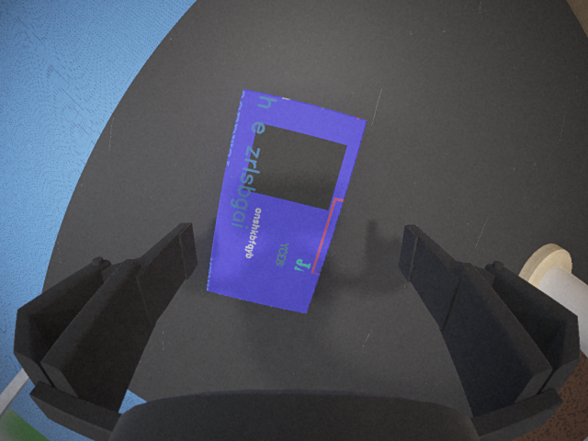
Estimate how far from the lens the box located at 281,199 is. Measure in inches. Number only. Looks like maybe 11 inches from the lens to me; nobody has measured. 7.6
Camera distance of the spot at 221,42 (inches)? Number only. 6.9
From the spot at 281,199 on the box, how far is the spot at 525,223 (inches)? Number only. 9.6
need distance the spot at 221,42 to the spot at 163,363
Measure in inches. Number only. 13
